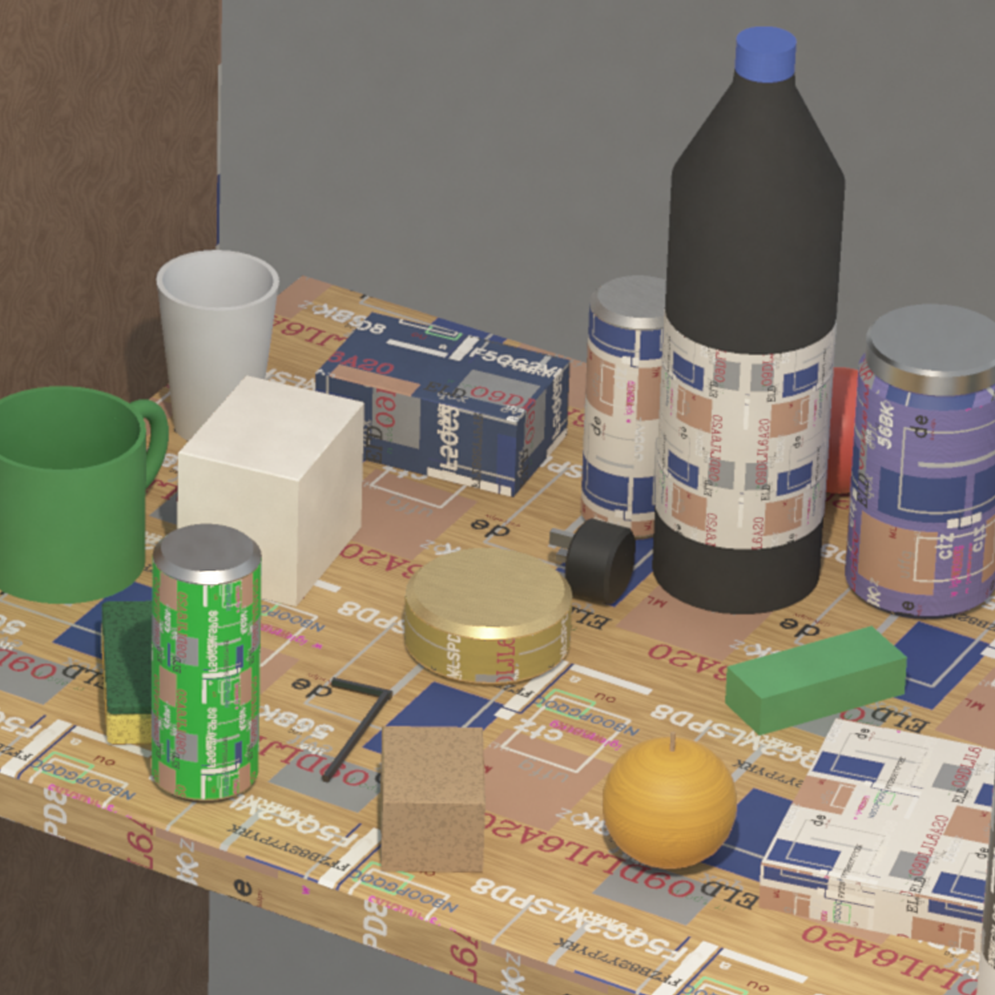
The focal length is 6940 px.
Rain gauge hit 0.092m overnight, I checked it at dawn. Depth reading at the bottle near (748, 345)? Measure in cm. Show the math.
True size ~ 8.8 cm
Edge pixels: (664, 315), (836, 325)
Apparent size = sqrt((836 - 664)**2 + (325 - 315)**2) = 172 px
Depth = focal length * true size / apparent size = 6940 * 8.8 / 172 = 355.1 cm
